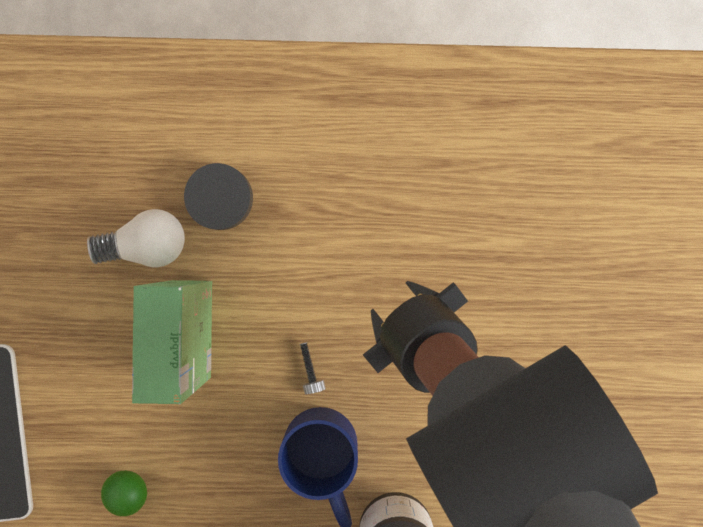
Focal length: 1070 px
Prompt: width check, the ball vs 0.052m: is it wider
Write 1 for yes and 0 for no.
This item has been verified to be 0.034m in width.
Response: 0

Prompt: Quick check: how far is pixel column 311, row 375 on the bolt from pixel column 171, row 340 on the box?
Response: 0.167m

